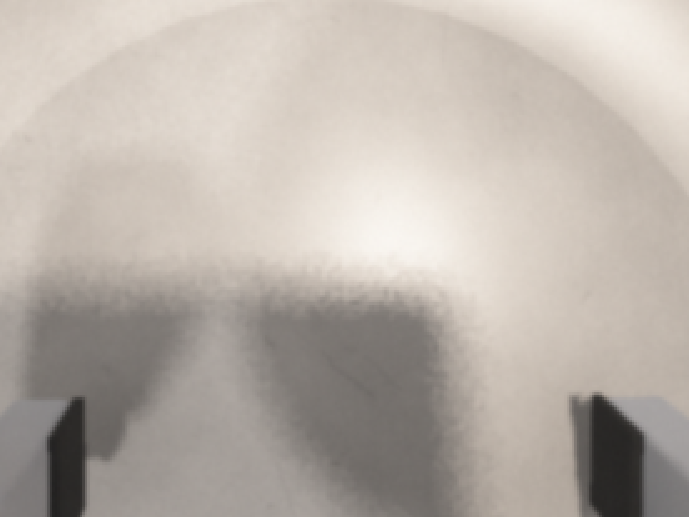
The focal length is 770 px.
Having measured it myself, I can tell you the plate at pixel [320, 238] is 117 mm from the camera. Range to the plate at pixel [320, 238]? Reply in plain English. The plate at pixel [320, 238] has a depth from the camera of 117 mm.
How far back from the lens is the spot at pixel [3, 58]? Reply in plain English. The camera sees the spot at pixel [3, 58] at a depth of 115 mm.
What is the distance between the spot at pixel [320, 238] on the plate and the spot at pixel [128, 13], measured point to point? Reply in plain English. Going straight from the spot at pixel [320, 238] on the plate to the spot at pixel [128, 13] covers 48 mm.
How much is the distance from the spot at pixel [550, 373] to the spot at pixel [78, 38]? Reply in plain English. The distance from the spot at pixel [550, 373] to the spot at pixel [78, 38] is 88 mm.
